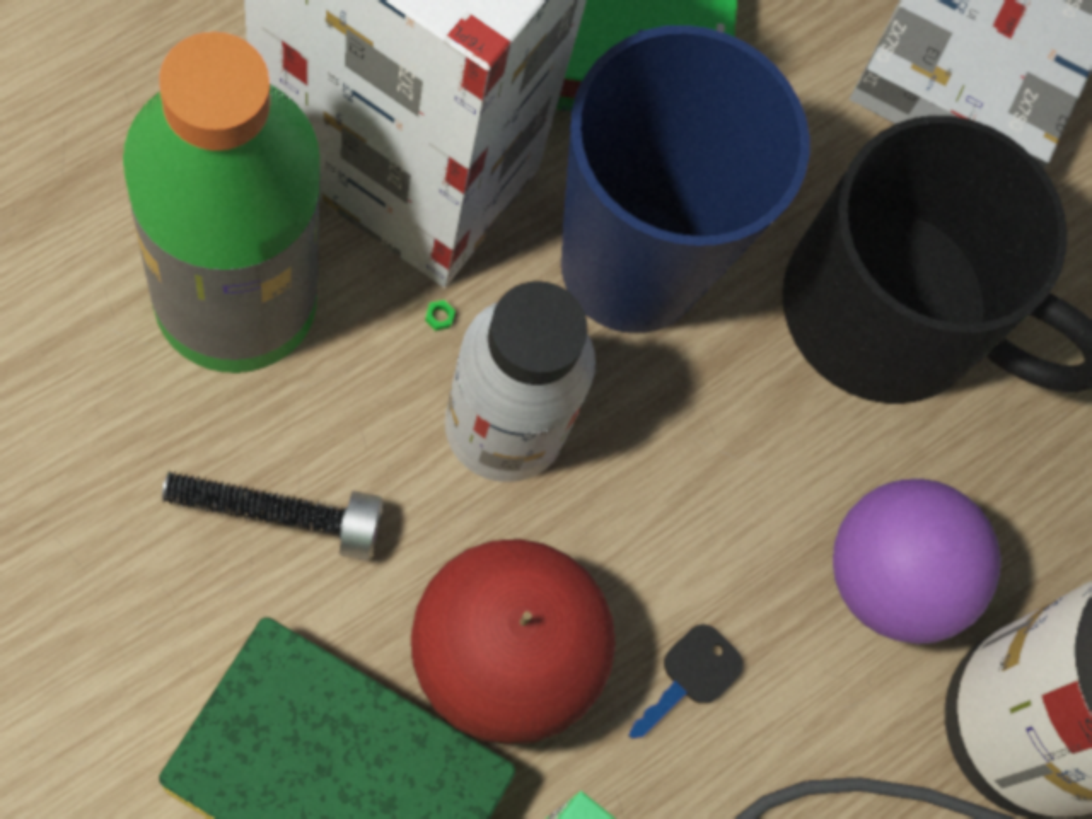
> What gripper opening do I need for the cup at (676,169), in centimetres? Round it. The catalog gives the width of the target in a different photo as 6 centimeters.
For the cup at (676,169), the width is 7 centimeters.
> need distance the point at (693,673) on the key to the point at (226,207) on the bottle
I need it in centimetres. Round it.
The Euclidean distance from the point at (693,673) on the key to the point at (226,207) on the bottle measures 23 centimeters.
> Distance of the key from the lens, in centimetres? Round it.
The key has a depth from the camera of 64 centimeters.
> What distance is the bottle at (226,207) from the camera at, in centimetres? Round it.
Along the camera's viewing axis, the bottle at (226,207) is 53 centimeters out.
